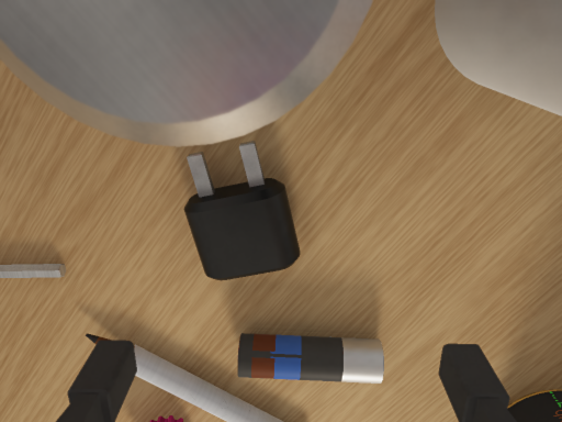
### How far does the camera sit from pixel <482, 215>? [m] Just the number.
0.206

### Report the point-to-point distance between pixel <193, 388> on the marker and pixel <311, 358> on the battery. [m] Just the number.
0.066

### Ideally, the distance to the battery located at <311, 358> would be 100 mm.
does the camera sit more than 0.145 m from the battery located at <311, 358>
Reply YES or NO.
YES

